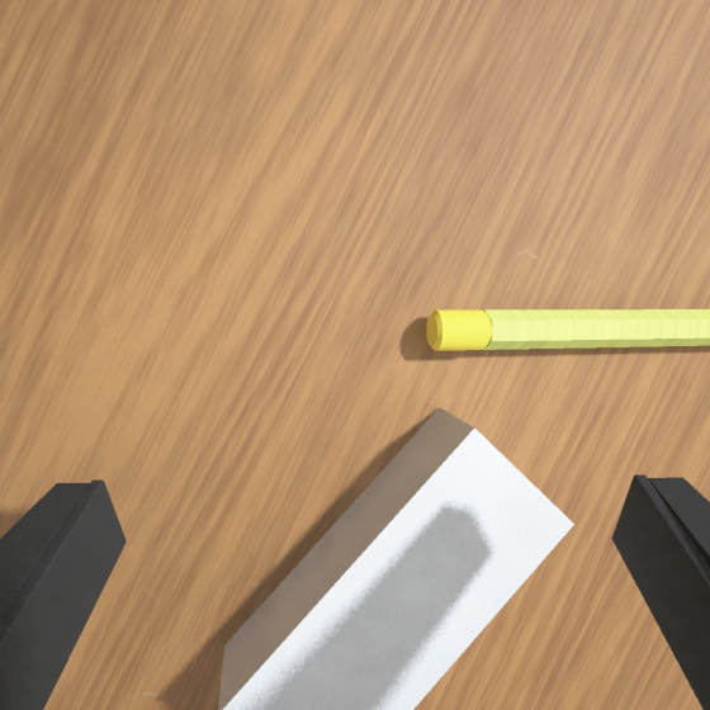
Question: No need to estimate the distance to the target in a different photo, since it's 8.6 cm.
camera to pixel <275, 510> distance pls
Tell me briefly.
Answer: About 12.7 cm.

